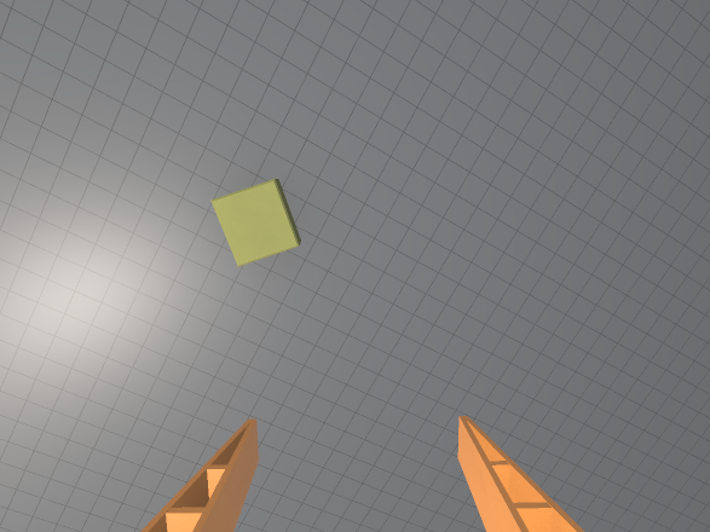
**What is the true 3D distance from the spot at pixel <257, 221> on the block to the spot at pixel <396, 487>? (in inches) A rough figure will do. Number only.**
7

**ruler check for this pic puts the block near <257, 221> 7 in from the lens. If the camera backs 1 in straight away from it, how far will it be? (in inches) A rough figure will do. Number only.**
8

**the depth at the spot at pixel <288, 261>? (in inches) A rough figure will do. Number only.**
8

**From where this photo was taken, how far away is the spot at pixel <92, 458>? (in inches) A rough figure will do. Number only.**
9

